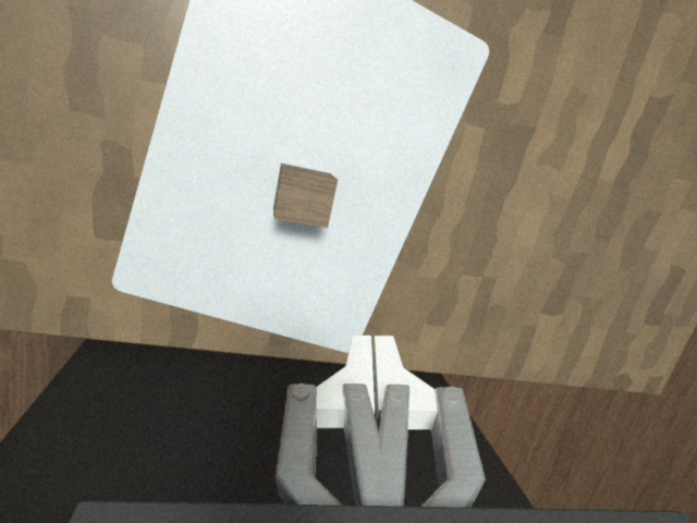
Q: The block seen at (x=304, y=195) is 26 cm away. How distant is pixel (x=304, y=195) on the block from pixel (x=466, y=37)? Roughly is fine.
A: I get 16 cm.
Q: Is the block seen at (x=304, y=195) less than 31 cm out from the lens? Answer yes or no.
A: yes
